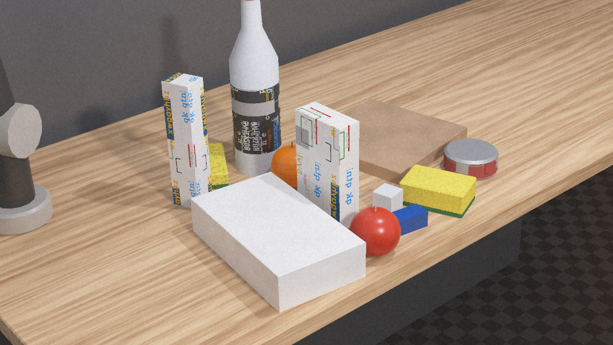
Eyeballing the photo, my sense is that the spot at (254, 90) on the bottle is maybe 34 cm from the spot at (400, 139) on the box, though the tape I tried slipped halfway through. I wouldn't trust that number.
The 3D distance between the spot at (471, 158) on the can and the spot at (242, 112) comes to 36 cm.
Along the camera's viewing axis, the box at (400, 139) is 154 cm out.
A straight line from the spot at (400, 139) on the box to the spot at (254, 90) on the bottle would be 27 cm long.
